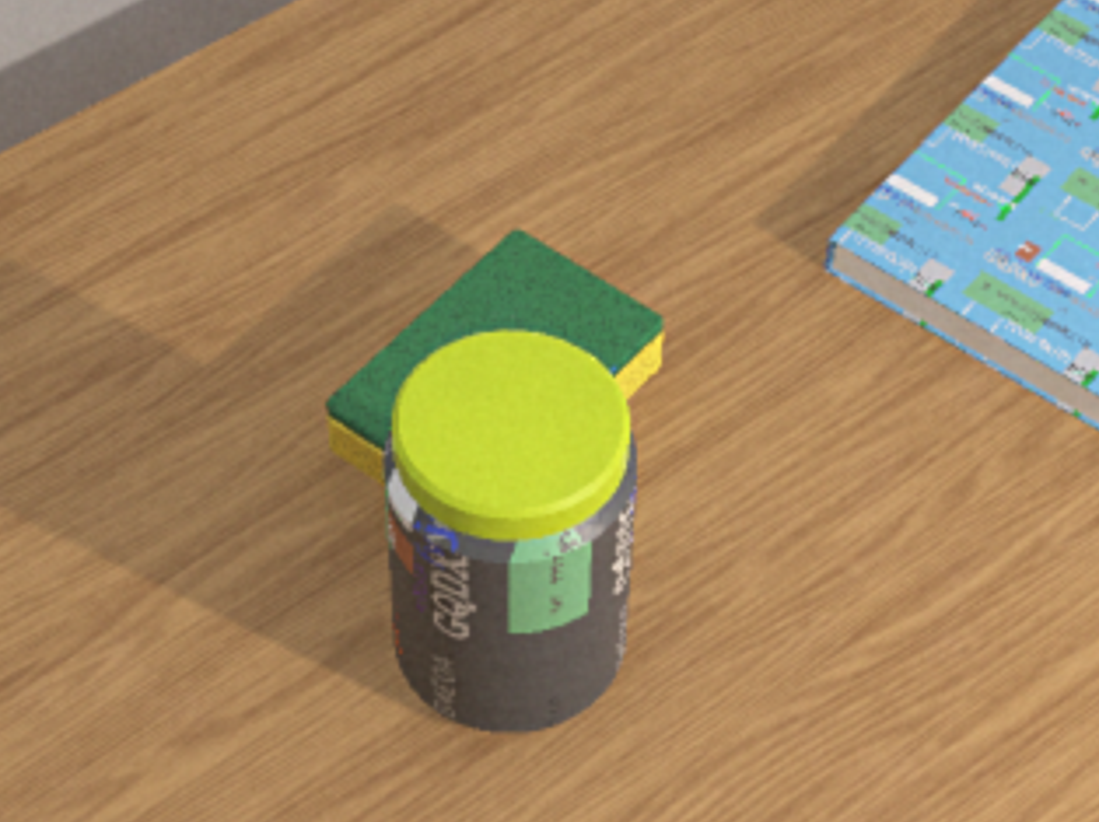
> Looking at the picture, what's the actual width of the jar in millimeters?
That'd be about 72 millimeters.
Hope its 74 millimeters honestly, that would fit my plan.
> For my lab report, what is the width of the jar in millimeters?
72 millimeters or so.
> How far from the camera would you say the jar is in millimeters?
Approximately 790 millimeters.
